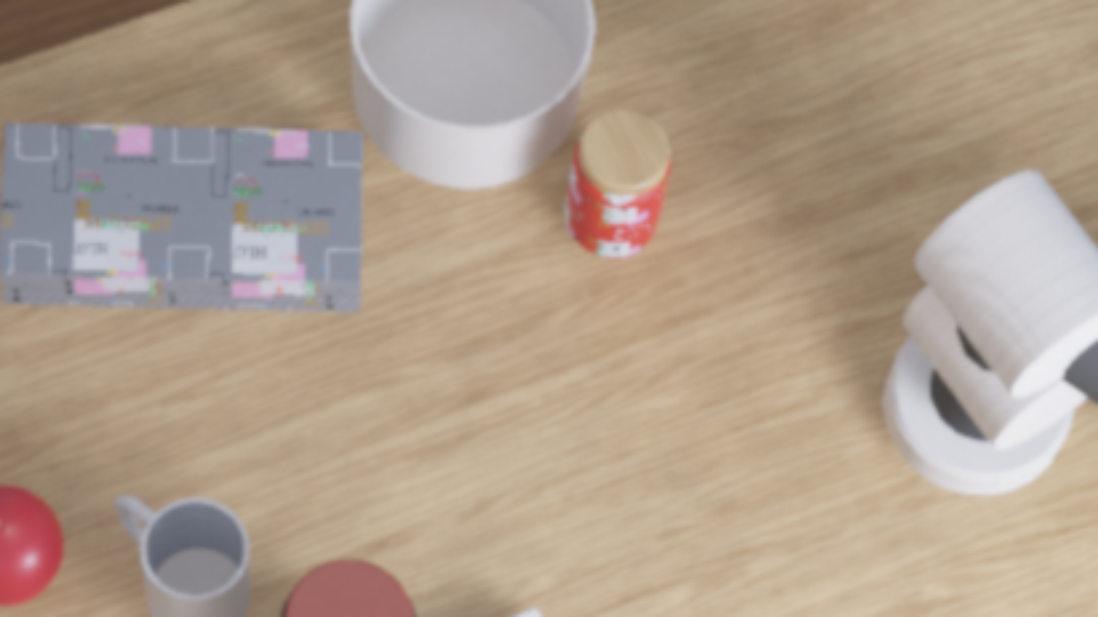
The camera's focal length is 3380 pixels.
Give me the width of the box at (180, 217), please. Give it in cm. 12 cm.
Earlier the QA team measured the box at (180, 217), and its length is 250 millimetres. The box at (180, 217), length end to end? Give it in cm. 25 cm.
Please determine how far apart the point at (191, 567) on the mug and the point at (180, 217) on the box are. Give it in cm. 25 cm.
